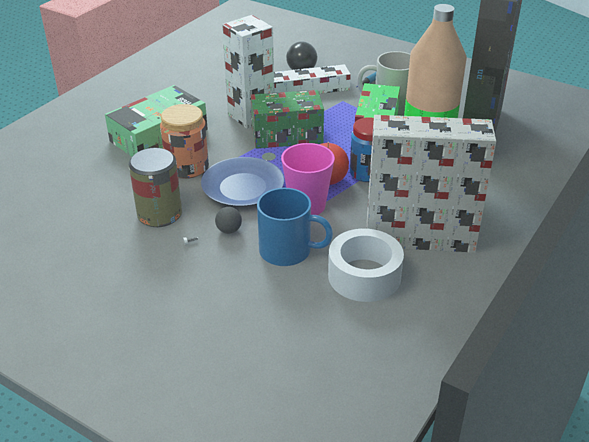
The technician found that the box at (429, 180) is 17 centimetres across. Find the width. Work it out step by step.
Actual span = 17.0 cm (given)
There's nothing to calculate: the width is 17.0 cm.
